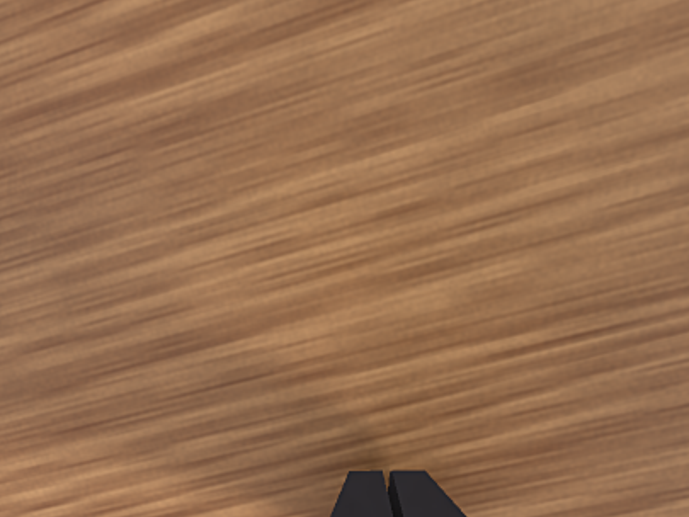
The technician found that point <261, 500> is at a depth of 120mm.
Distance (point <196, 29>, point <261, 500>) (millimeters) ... 72
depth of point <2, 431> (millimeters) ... 121
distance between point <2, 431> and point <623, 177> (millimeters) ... 102
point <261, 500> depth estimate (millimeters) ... 120
